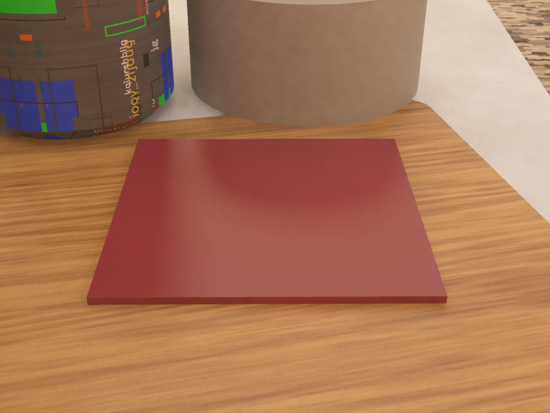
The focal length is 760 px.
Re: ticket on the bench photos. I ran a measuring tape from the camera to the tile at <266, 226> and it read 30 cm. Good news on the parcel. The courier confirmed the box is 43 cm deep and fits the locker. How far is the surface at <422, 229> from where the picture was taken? 29.8 cm
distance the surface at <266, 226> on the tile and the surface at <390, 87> 13.2 cm
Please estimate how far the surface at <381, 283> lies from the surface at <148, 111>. 17.1 cm
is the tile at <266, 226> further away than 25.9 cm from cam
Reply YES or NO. YES
